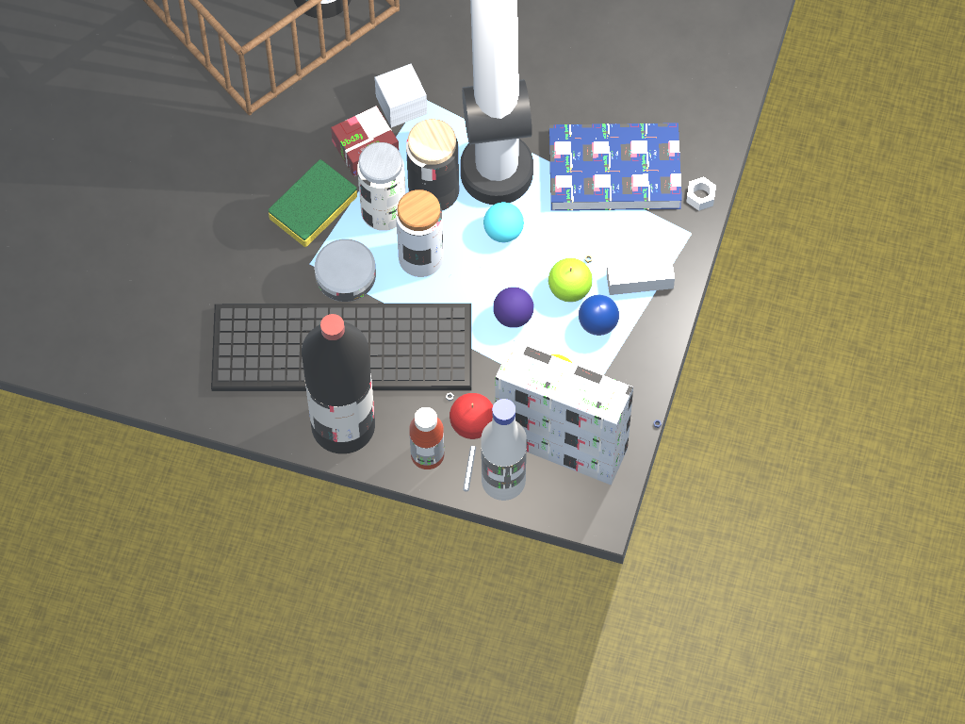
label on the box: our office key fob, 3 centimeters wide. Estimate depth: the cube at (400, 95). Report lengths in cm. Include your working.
Actual span ≈ 6.6 cm
Edge pixels: (379, 103), (422, 87)
Span in pixels = √((422 - 379)² + (103 - 87)²) = 46 px
Focal length ≈ 3070 px
Distance = focal length · actual span / span in pixels = 3070 · 6.6 / 46 = 440.5 cm
